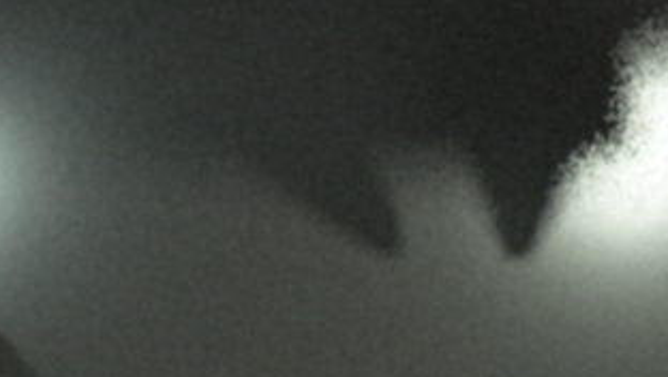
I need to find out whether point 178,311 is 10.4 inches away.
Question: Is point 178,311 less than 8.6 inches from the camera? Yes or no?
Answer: Yes

